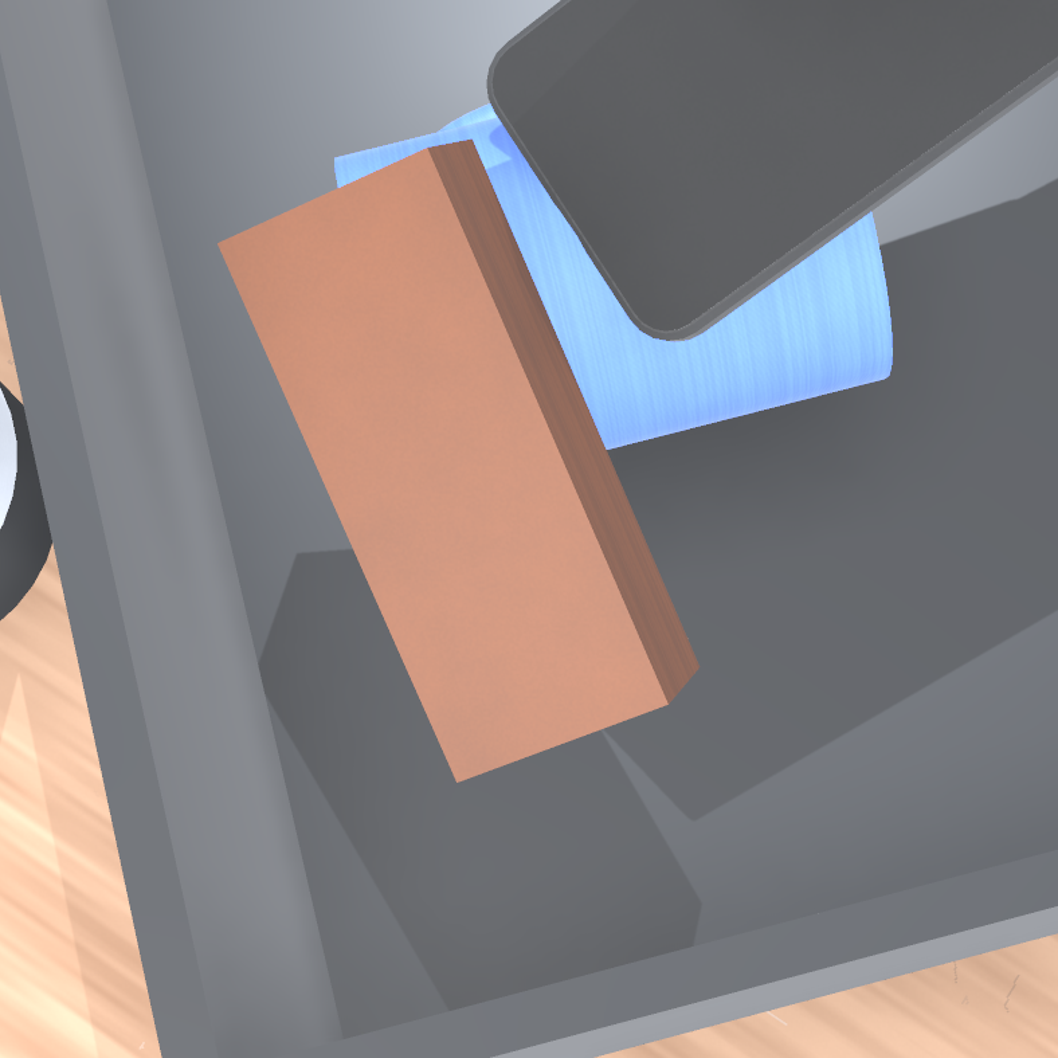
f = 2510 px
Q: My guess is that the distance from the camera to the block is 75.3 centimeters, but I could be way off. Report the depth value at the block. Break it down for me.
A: Actual span ≈ 12.1 cm
Edge pixels: (342, 185), (580, 736)
Span in the image = √((580 − 342)² + (736 − 185)²) = 600 px
Depth = focal length × actual span ÷ span in the image = 2510 × 12.1 ÷ 600 = 50.6 cm
